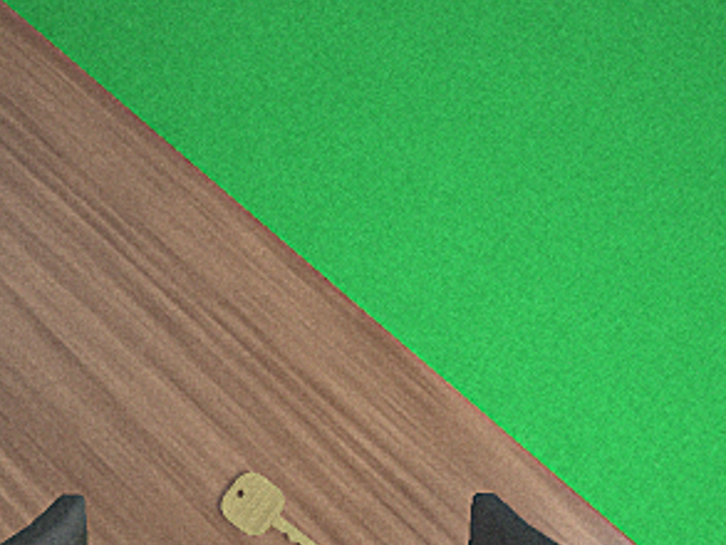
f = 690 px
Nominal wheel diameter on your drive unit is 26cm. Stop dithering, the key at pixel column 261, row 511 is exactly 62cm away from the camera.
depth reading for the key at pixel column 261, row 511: 62cm
